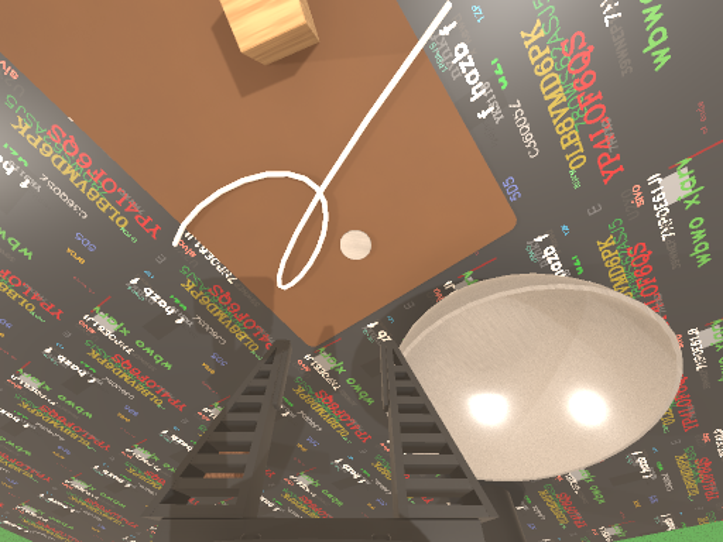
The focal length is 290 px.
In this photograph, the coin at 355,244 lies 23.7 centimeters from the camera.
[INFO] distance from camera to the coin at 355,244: 23.7 centimeters
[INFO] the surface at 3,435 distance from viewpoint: 39.6 centimeters
